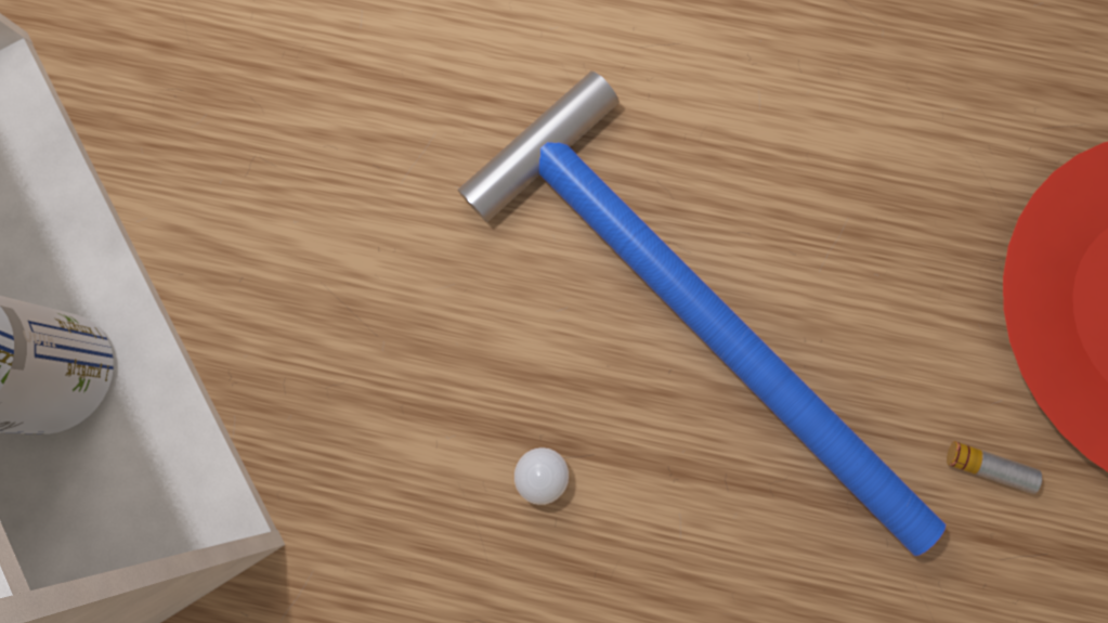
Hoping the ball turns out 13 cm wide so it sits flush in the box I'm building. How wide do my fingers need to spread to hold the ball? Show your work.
Depth: about 51.4 cm
Edges: (515, 476), (568, 476)
Apparent size = 568 - 515 = 53 px
Focal length: about 940 px
Physical size = depth * apparent size / focal length = 51.4 * 53 / 940 = 2.9 cm
